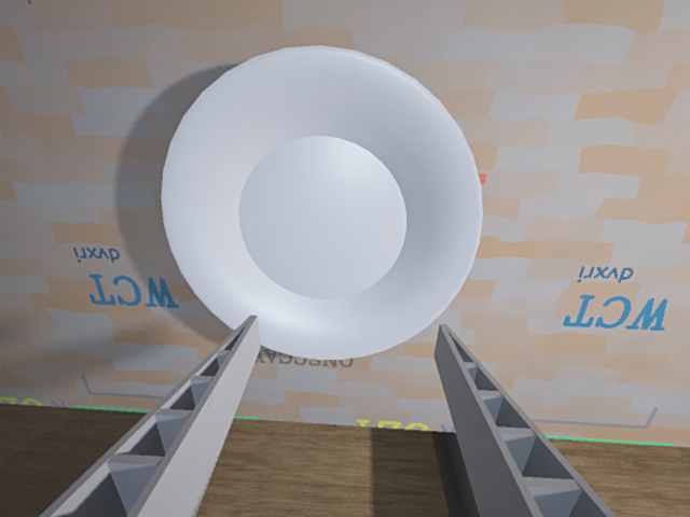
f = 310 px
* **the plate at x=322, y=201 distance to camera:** 8 in
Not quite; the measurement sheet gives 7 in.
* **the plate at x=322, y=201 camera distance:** 7 in
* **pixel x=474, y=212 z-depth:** 6 in
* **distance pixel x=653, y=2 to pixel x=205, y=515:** 26 in
